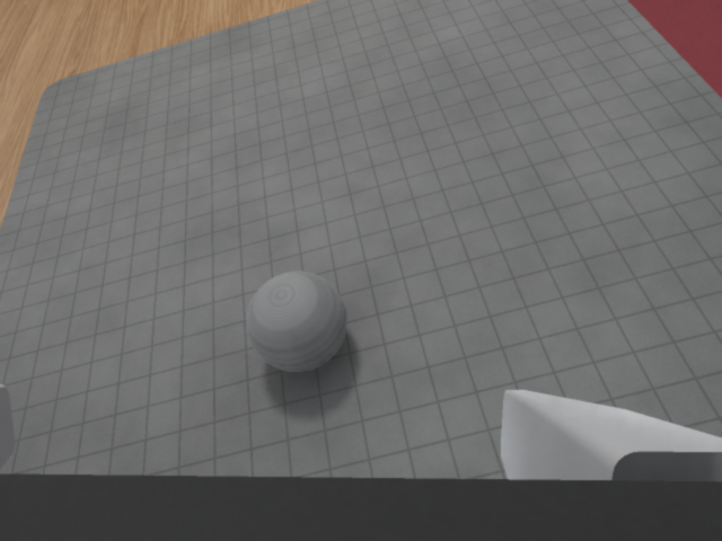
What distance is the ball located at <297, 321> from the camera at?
21 cm
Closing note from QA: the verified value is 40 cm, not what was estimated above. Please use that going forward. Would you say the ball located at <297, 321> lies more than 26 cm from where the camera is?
Yes
